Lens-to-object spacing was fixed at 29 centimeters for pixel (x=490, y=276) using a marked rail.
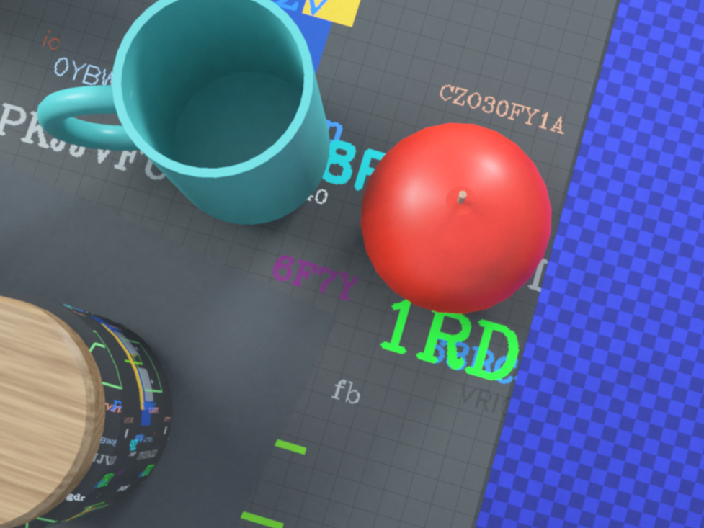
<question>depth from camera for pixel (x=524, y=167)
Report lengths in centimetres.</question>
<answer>29 centimeters.</answer>
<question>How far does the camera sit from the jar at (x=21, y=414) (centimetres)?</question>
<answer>25 centimeters.</answer>
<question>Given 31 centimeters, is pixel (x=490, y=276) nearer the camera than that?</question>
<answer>Yes.</answer>
